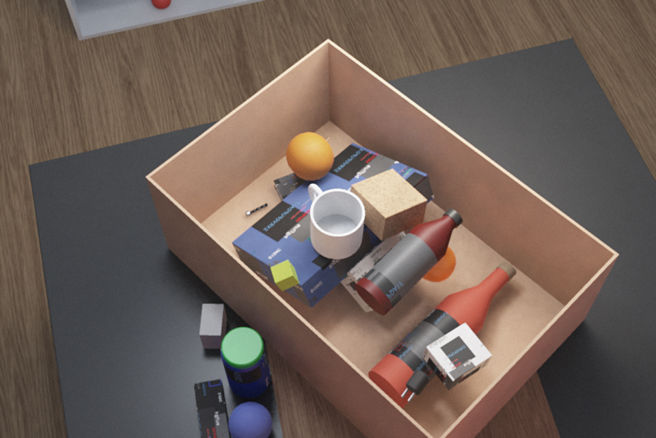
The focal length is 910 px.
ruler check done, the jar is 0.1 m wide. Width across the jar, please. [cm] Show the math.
Real size = 10.0 cm, as given
There's nothing to calculate: the width is 10.0 cm.
